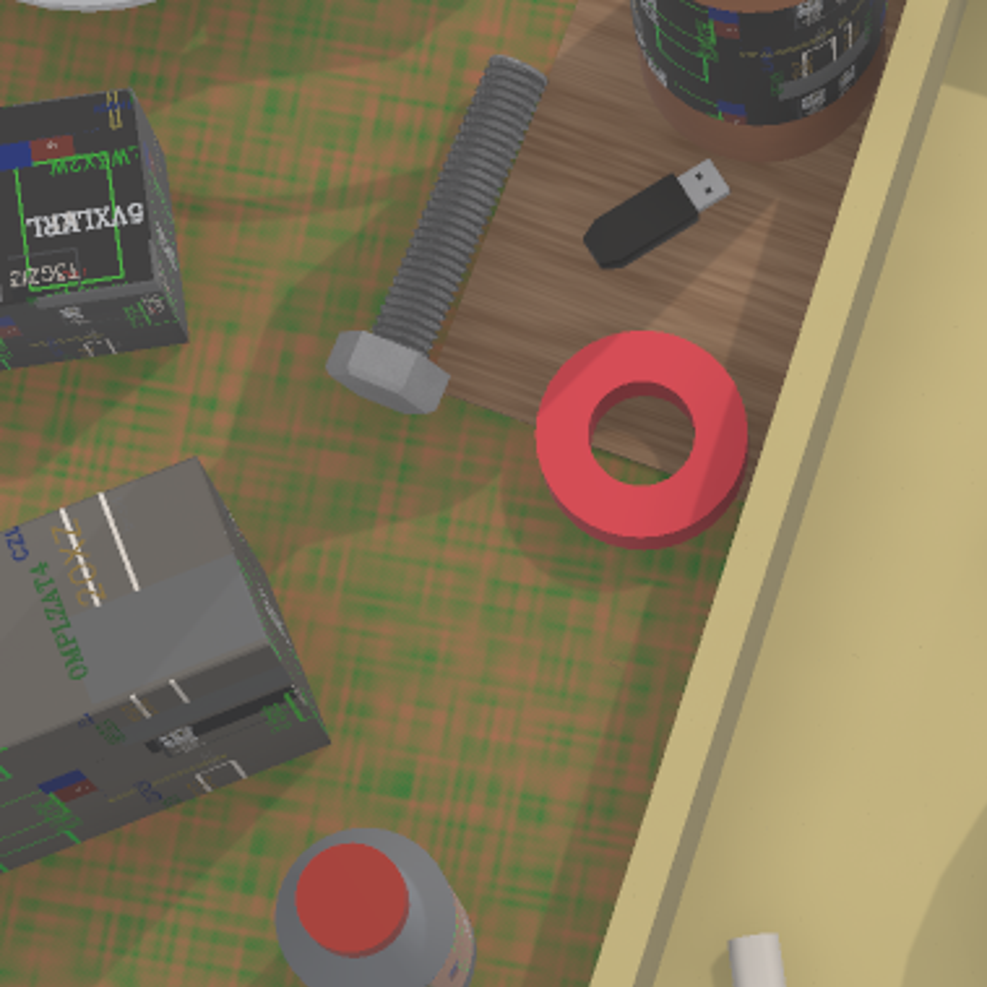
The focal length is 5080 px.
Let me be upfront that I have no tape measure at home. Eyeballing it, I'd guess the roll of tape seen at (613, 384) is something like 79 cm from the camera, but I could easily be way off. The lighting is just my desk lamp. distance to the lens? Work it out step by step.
True size ≈ 6.2 cm
Edges: (537, 440), (746, 440)
Size in the image = 746 − 537 = 209 px
Depth = focal length × true size ÷ size in the image = 5080 × 6.2 ÷ 209 = 150.7 cm
